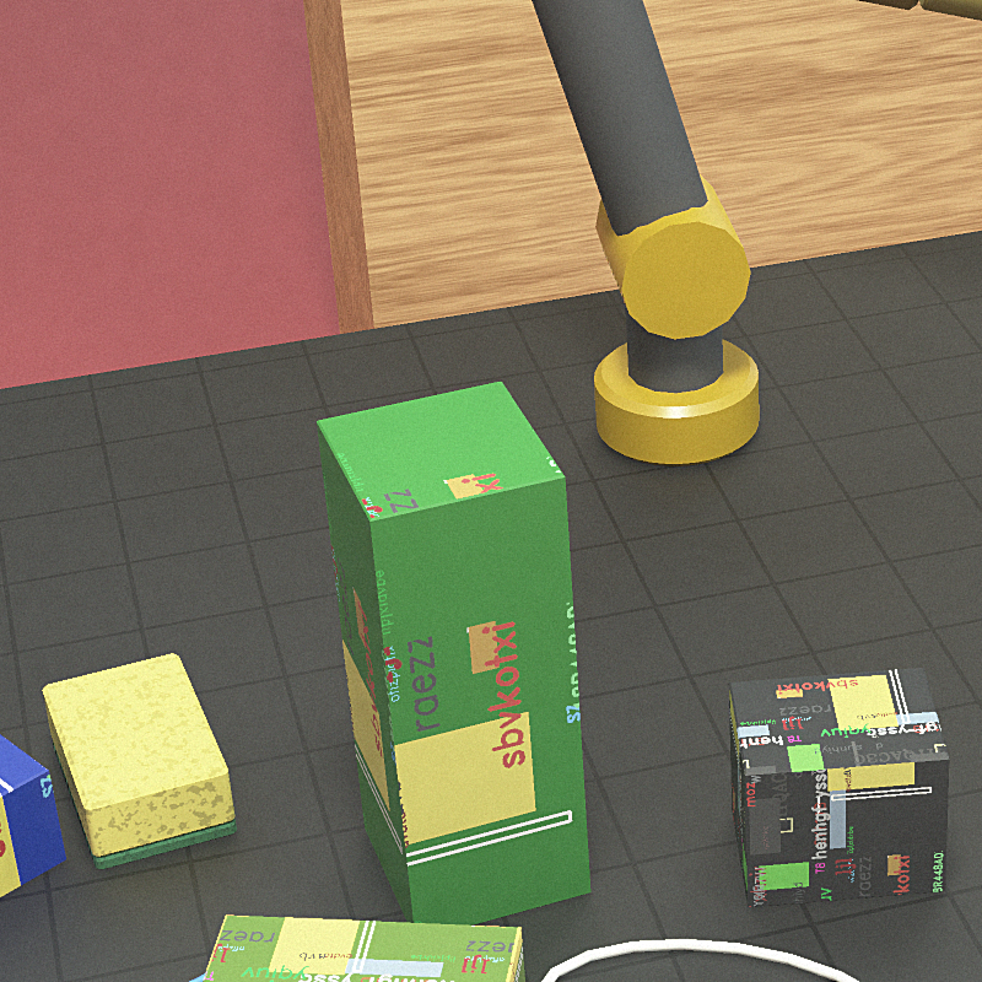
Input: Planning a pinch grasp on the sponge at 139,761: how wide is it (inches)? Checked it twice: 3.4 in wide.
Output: 3.4 in
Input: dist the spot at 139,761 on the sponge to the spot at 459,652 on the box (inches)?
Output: Straight line: 10.2 in.
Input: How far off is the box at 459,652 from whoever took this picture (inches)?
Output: The camera is 55 in from the box at 459,652.
